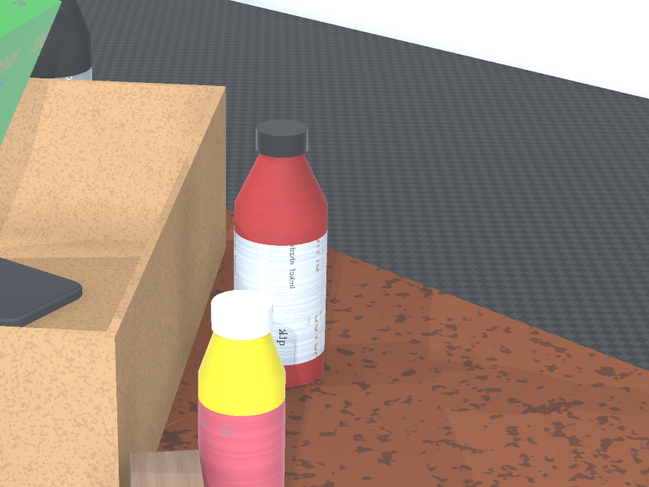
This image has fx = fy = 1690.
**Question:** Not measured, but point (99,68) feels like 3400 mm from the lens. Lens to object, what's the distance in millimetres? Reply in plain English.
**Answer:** Its depth is about 4494mm.

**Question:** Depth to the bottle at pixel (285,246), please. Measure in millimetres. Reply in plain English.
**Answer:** About 971mm.

